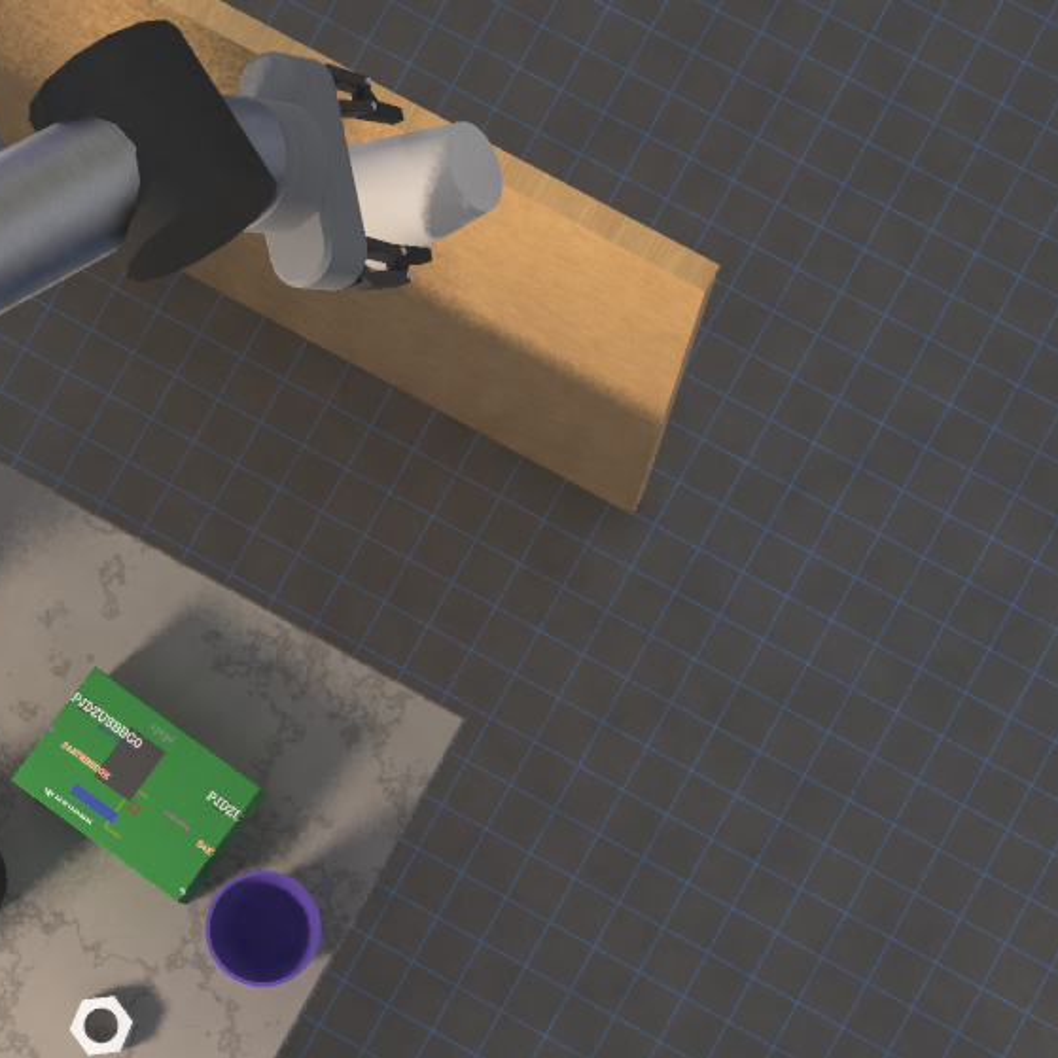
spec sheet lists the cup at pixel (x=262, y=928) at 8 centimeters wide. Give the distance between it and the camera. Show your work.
True size ~ 8.0 cm (as stated)
Opposite edges: (221, 969), (303, 887)
Apparent size = sqrt((303 - 221)**2 + (969 - 887)**2) = 116 px
Focal length ~ 2690 px
Depth = focal length * true size / apparent size = 2690 * 8.0 / 116 = 185.5 cm
